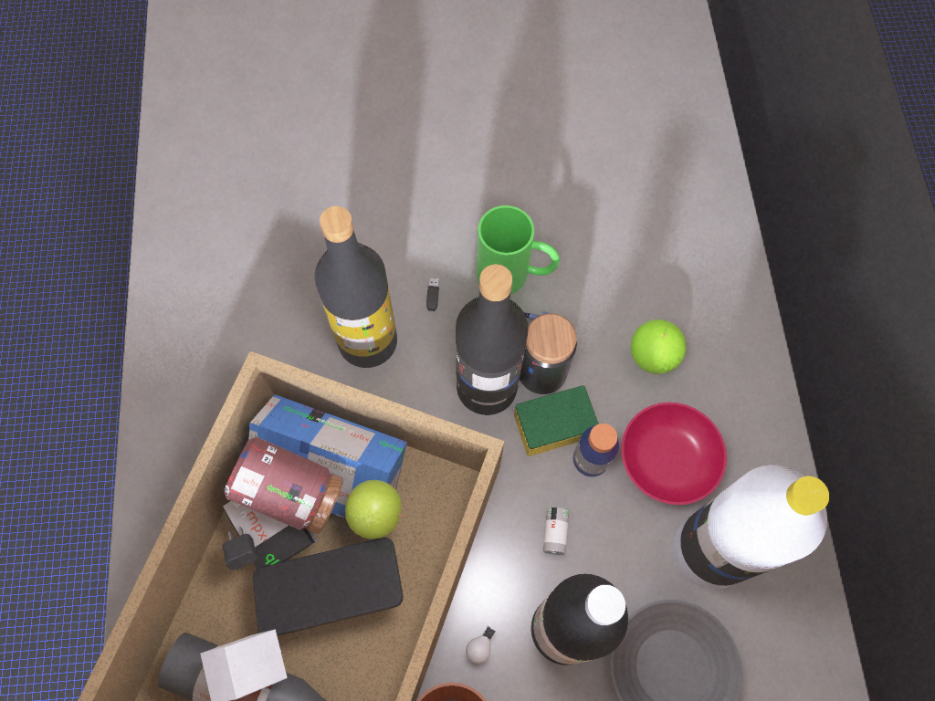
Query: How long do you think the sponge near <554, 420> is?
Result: It's about 0.092 meters long.
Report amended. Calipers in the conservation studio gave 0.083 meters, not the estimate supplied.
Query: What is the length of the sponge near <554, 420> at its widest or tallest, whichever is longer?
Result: According to the information above, 0.083 meters.
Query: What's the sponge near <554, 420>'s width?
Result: 0.056 meters wide.
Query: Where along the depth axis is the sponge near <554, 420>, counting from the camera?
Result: The camera is 0.927 meters from the sponge near <554, 420>.
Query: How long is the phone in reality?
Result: It's 0.14 meters long.
